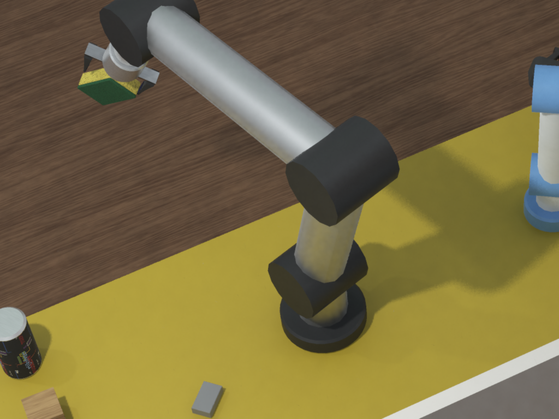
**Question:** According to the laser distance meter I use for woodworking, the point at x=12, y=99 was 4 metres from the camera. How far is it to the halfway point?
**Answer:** 2 metres

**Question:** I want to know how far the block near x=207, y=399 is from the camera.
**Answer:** roughly 2.52 metres

